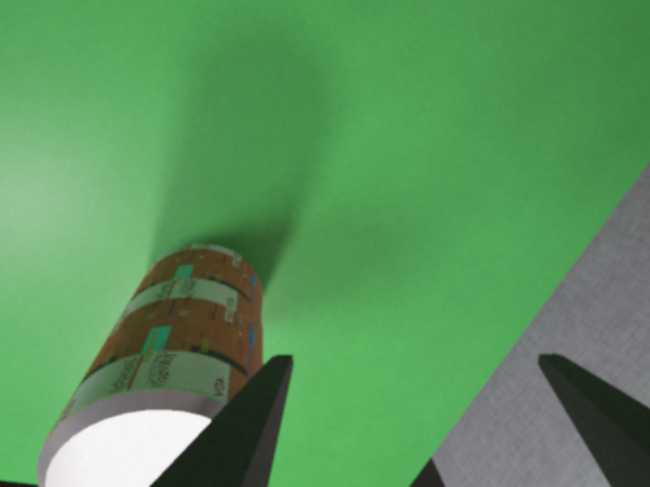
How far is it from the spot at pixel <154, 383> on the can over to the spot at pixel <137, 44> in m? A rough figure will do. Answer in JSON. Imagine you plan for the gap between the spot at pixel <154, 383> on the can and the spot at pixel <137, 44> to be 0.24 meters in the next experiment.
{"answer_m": 0.15}

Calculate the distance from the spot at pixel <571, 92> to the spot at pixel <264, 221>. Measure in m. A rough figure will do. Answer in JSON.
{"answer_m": 0.2}

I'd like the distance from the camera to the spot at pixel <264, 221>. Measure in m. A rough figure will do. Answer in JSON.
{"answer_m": 0.22}

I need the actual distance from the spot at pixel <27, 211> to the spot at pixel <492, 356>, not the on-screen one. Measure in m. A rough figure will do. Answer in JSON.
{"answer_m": 0.31}

